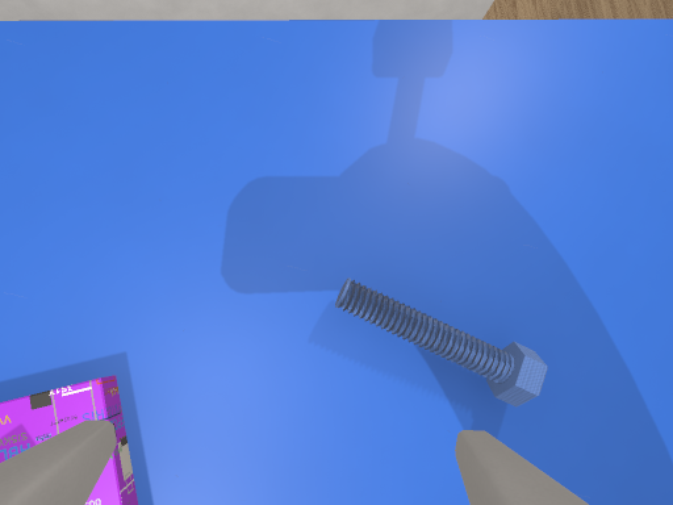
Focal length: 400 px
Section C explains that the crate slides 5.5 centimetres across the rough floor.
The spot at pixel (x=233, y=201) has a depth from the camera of 25.5 centimetres.
